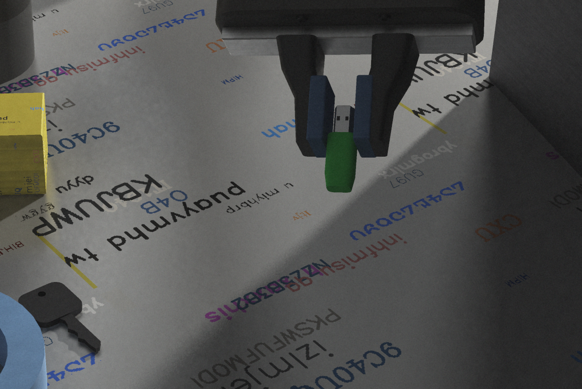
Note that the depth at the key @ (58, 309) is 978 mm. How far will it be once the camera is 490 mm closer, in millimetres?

488 mm

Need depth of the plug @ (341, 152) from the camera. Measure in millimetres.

approximately 814 mm

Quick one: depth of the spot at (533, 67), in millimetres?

approximately 1165 mm

